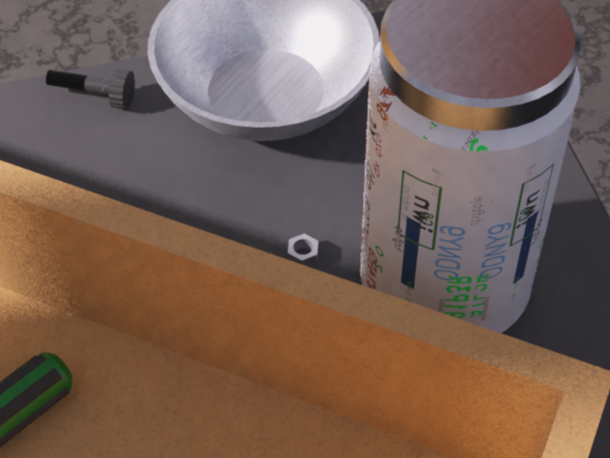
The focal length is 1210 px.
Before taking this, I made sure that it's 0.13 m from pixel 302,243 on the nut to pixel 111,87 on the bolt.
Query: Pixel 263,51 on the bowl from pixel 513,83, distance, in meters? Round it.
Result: I get 0.25 m.
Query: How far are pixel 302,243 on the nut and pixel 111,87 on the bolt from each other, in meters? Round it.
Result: It's 0.13 m, as stated.
